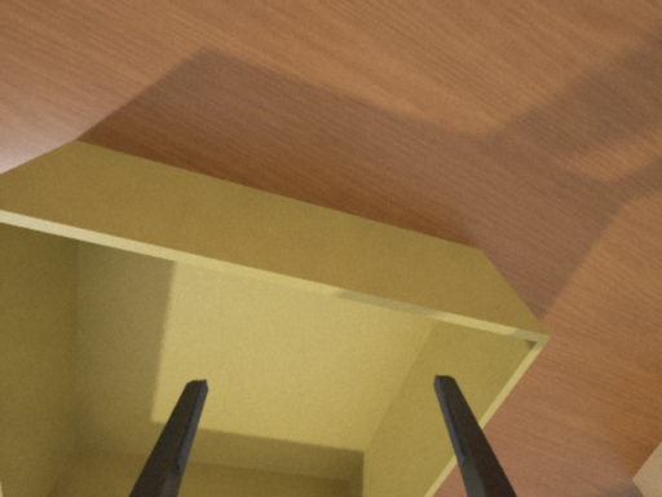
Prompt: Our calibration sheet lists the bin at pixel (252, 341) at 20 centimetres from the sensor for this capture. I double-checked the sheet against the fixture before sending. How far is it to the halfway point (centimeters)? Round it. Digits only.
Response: 10

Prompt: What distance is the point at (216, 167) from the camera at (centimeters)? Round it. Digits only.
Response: 16

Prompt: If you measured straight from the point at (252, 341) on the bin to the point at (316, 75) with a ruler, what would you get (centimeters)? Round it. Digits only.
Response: 13

